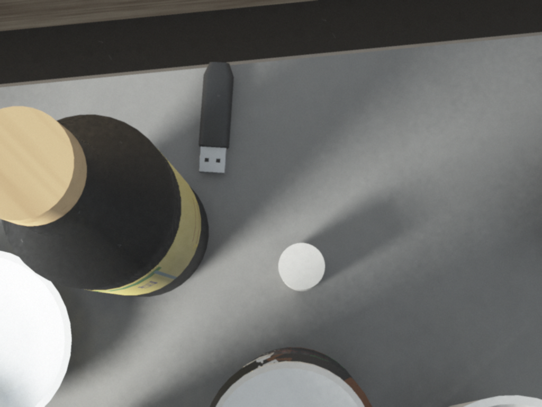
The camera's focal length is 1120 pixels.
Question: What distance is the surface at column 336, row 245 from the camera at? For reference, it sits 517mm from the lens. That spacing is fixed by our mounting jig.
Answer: 517mm.

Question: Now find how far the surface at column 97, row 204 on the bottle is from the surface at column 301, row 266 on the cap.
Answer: 174mm.

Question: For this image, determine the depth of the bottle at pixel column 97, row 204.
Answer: 329mm.

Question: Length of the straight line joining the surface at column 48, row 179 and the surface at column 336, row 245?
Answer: 245mm.

